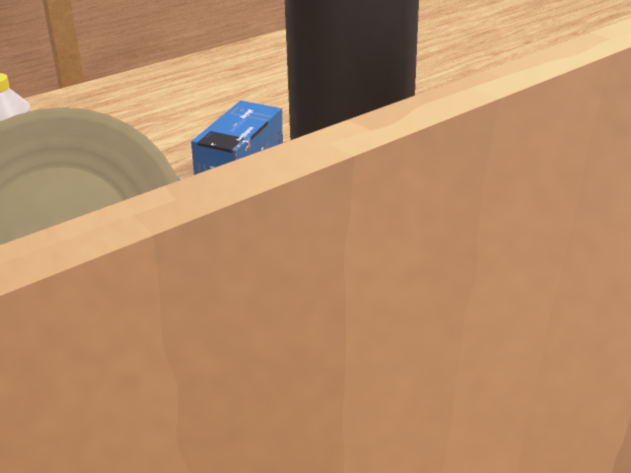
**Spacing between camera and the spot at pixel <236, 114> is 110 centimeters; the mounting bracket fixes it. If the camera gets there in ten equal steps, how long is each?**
11 centimeters.

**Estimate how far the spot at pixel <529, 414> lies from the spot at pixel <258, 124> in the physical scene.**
Around 71.1 centimeters.

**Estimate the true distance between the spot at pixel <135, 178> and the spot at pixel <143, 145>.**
Around 3.1 centimeters.

